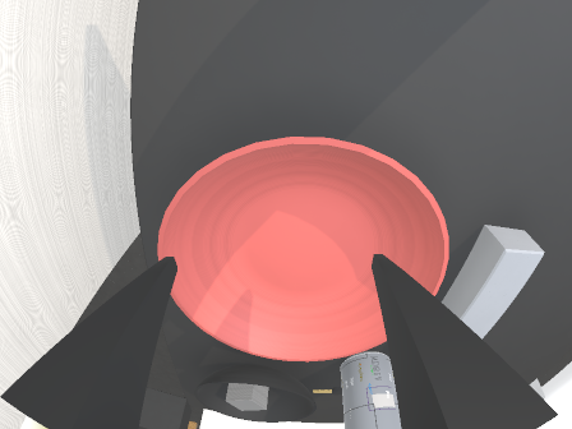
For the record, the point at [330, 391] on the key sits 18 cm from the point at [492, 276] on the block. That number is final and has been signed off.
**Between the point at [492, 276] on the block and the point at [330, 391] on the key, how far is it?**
18 cm

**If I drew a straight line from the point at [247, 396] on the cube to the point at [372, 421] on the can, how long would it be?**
9.8 cm

